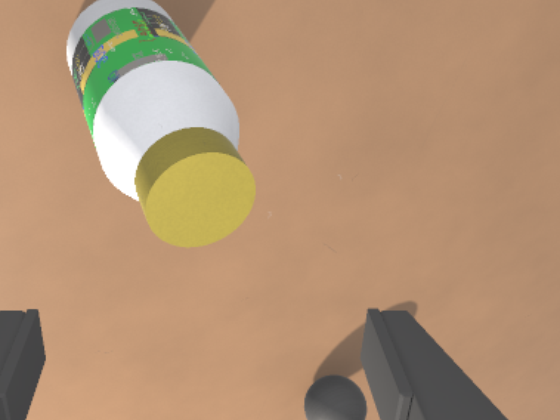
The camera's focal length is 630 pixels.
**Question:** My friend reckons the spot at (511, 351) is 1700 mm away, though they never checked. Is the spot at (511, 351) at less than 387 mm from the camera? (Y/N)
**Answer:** N

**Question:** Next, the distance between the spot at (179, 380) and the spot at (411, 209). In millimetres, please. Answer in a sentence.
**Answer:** Taking depth into account, the spot at (179, 380) and the spot at (411, 209) are 166 mm apart.

